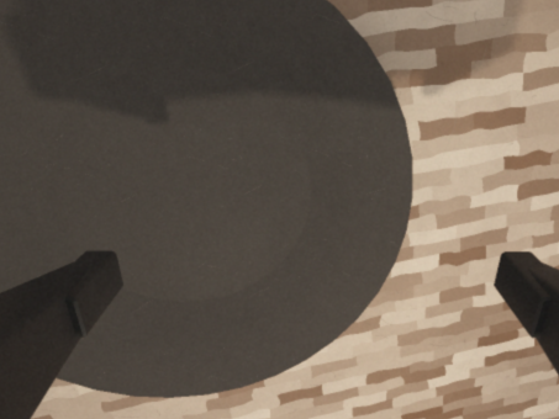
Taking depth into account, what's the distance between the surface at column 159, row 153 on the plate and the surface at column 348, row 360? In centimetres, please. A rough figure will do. 16 centimetres
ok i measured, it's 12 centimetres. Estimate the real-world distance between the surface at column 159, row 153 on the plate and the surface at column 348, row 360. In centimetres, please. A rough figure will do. 12 centimetres
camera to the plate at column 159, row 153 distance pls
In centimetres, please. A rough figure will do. 12 centimetres
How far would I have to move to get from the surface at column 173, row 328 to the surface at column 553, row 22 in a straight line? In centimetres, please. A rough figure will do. 17 centimetres
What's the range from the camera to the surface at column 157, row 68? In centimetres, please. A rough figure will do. 11 centimetres
